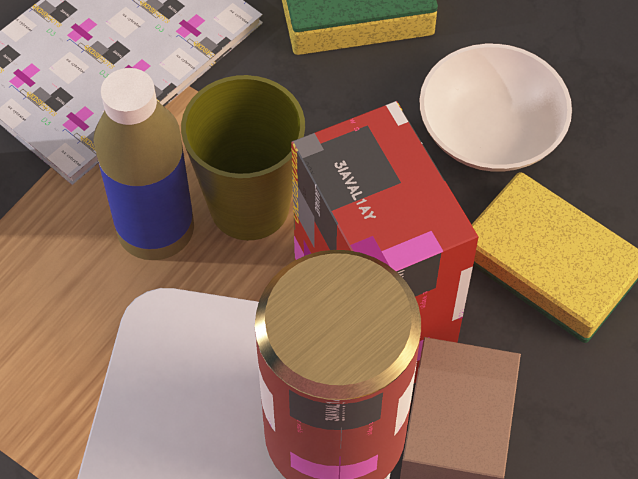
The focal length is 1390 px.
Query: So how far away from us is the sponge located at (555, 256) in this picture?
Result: 87.6cm.
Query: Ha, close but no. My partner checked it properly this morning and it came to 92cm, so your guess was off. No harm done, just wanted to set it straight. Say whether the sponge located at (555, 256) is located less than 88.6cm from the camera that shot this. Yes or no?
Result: No.
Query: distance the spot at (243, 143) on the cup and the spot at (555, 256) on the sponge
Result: 22.5cm.
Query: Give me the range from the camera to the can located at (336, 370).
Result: 56.3cm.
